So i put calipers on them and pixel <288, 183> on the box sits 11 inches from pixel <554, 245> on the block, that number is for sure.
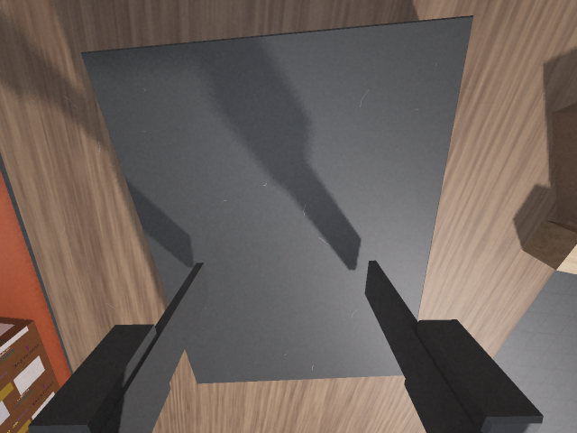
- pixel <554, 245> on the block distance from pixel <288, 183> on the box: 11 inches
